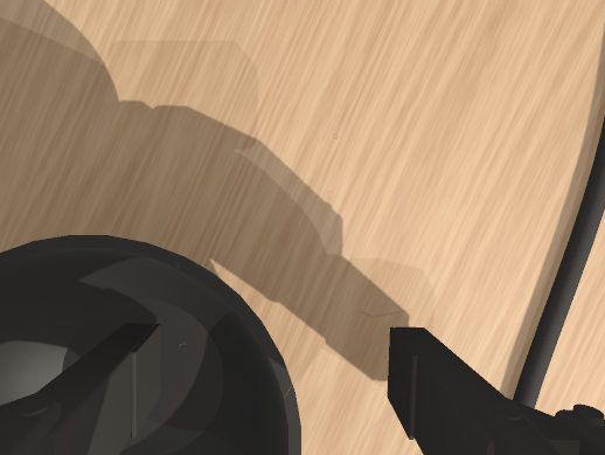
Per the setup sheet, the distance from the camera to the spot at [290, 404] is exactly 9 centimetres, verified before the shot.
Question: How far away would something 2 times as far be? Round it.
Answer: 18 centimetres

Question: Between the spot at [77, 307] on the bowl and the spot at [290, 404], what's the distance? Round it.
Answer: 7 centimetres

